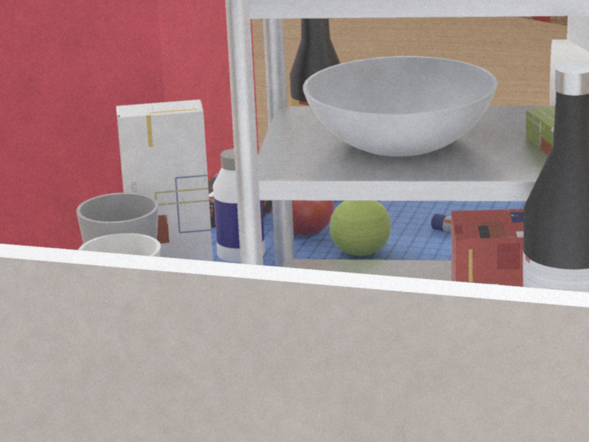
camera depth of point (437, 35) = 5.21 m
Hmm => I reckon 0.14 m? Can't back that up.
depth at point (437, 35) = 5.21 m
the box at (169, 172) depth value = 1.66 m
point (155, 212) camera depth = 1.6 m
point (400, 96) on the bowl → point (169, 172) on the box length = 0.24 m
